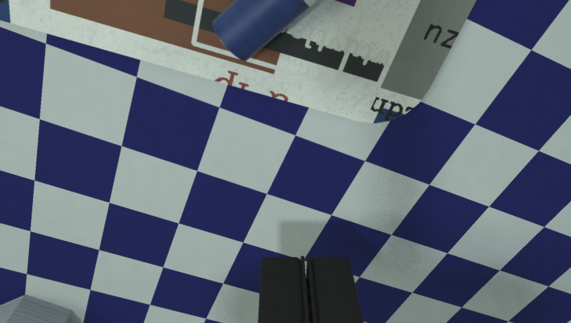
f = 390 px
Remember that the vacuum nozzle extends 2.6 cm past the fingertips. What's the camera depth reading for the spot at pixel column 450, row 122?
The camera is 13.6 cm from the spot at pixel column 450, row 122.

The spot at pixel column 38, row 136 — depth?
Depth: 13.9 cm.

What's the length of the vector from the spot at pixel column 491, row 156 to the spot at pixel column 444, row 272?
Just about 6.2 cm.

